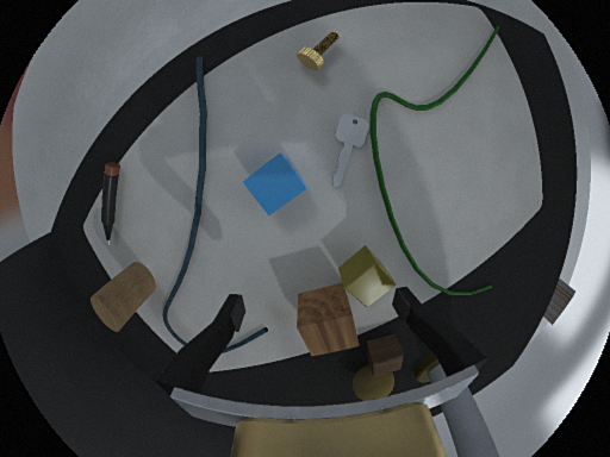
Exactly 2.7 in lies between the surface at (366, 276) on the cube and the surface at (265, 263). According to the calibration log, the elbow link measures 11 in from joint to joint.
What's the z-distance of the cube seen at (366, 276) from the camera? The camera is 4.4 in from the cube seen at (366, 276).
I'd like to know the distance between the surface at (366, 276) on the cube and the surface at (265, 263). 2.7 in
